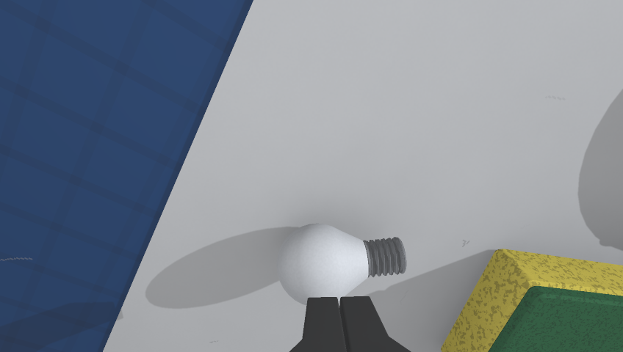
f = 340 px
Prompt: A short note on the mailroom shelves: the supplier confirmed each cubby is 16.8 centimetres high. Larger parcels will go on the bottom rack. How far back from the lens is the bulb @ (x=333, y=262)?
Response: About 11.2 centimetres

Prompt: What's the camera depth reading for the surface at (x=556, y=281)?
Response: About 13.4 centimetres

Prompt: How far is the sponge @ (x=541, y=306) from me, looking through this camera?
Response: About 12.6 centimetres

